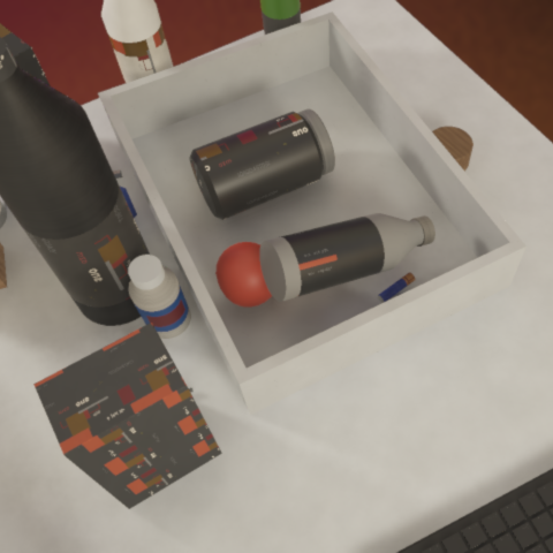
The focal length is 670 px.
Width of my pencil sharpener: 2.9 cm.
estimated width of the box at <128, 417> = 9.1 cm.
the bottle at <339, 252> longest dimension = 18.1 cm.
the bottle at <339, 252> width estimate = 5.7 cm.
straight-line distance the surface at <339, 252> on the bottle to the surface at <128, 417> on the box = 24.3 cm.
